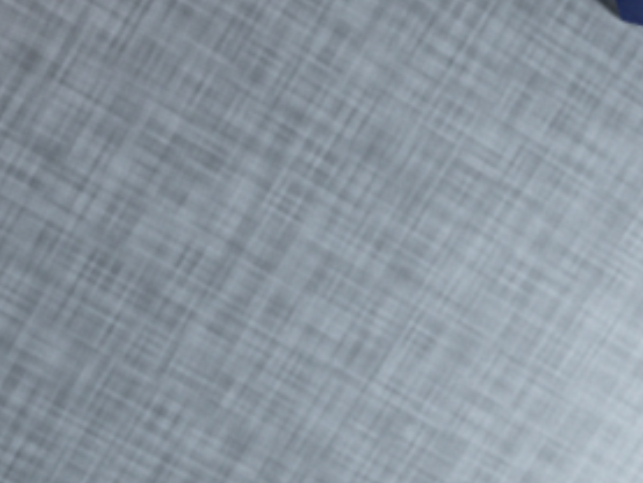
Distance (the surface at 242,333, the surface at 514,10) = 0.086 m
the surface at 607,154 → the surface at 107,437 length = 0.121 m
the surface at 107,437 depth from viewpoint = 0.347 m
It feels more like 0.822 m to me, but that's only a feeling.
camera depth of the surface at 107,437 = 0.347 m
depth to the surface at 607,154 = 0.366 m
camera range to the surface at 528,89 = 0.357 m
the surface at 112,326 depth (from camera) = 0.341 m
